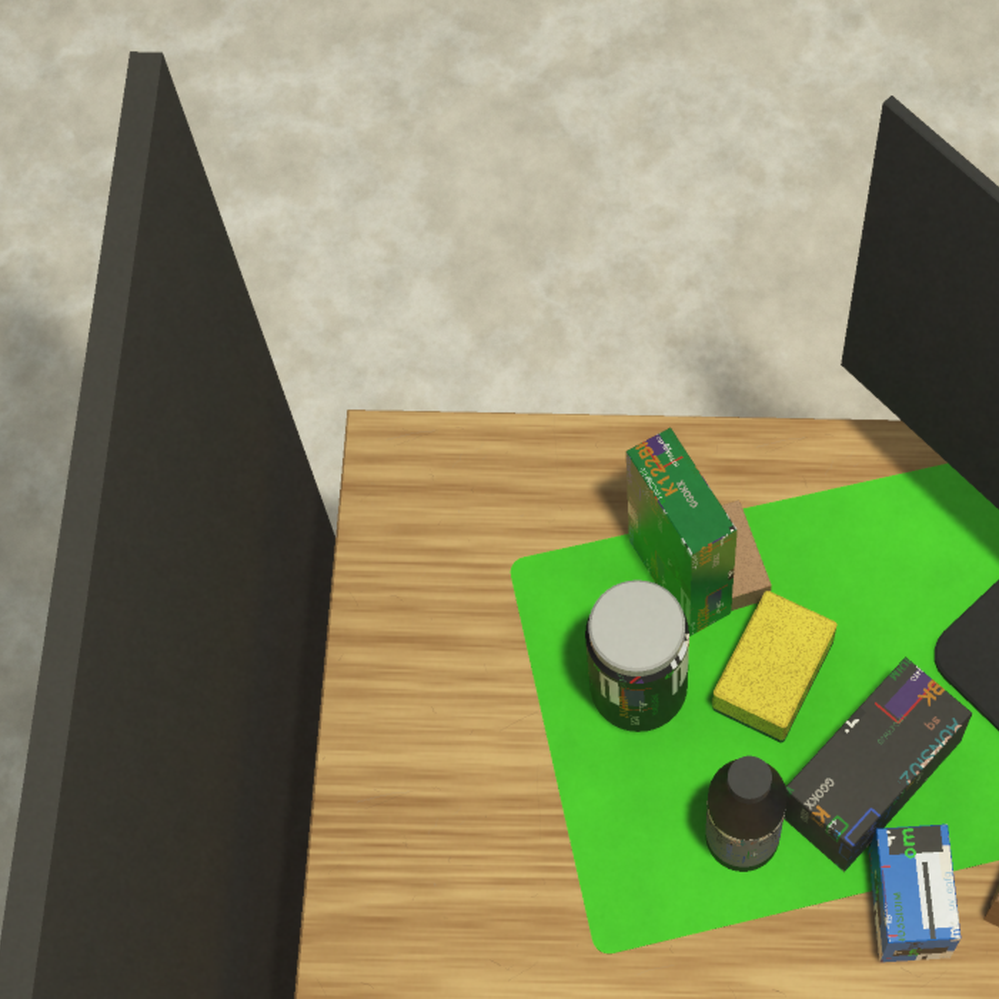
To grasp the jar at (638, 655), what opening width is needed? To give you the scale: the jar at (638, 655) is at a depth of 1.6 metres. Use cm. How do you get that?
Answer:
Distance from the camera: about 160.0 cm (from the question)
Edge pixels: (587, 656), (688, 656)
Apparent size = 688 - 587 = 101 px
Focal length: about 2230 px
True size = distance from the camera * apparent size / focal length = 160.0 * 101 / 2230 = 7.2 cm
